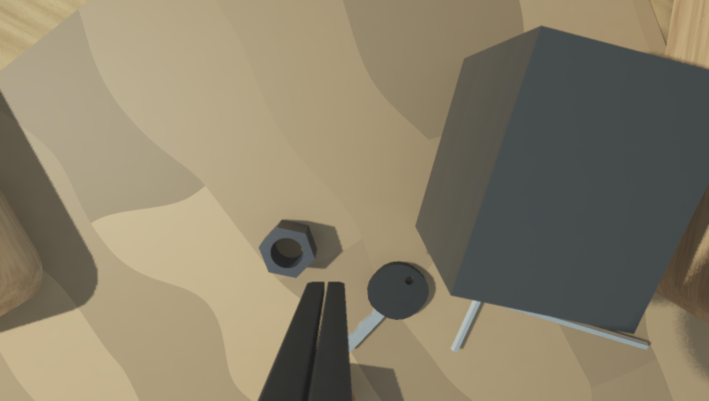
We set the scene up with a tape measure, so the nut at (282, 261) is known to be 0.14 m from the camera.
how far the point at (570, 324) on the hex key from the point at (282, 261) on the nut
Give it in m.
The Euclidean distance from the point at (570, 324) on the hex key to the point at (282, 261) on the nut measures 0.122 m.

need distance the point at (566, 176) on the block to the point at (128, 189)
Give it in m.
The segment joining the point at (566, 176) on the block and the point at (128, 189) has a length of 0.146 m.

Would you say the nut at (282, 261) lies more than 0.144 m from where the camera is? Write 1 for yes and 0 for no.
0

